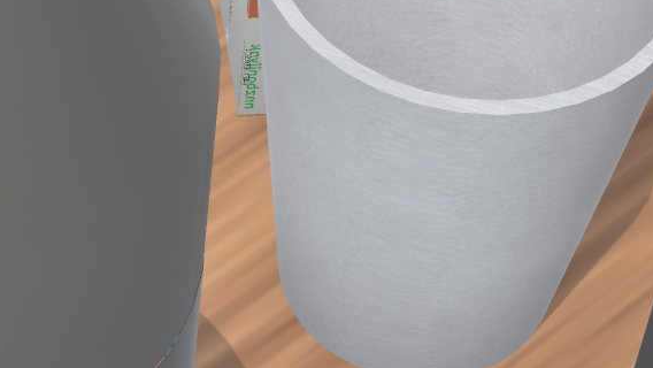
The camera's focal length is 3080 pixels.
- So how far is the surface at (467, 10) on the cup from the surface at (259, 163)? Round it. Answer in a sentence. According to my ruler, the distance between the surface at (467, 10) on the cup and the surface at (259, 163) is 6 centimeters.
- As the crow flies, the surface at (467, 10) on the cup to the surface at (259, 163) is 6 centimeters.
